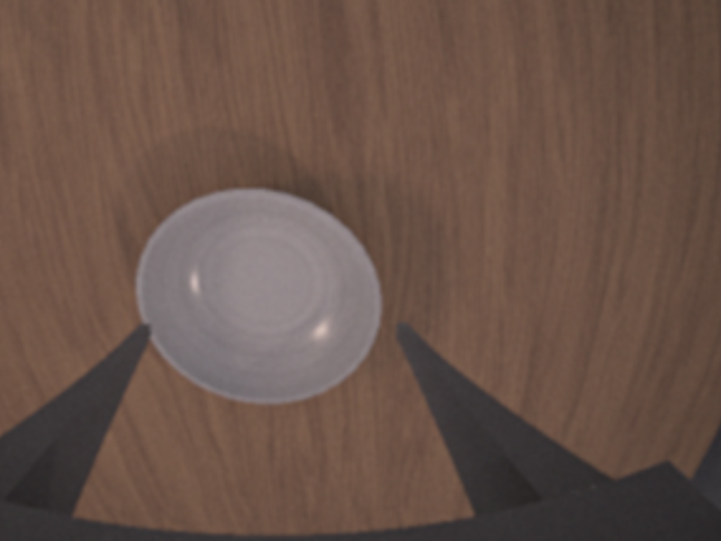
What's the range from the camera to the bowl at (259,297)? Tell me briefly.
The depth is 303 millimeters.
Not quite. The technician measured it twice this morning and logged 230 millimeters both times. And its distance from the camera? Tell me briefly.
230 millimeters.
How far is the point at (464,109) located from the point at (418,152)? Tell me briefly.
I get 29 millimeters.
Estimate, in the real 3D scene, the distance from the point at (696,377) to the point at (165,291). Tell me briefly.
It comes to 364 millimeters.
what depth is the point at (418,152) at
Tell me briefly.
It's 206 millimeters away.
